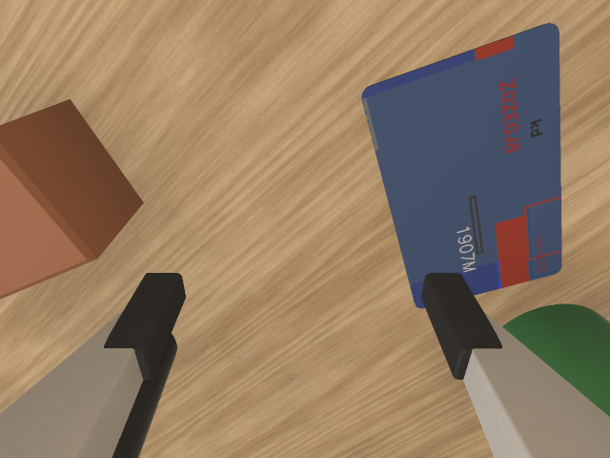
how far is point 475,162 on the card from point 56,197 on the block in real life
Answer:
Around 4.6 inches
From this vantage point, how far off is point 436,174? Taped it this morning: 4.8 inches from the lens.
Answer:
4.8 inches
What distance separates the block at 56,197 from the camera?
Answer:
Around 3.6 inches
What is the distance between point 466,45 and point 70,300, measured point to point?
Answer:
Around 6.3 inches
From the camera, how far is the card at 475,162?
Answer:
Around 4.7 inches
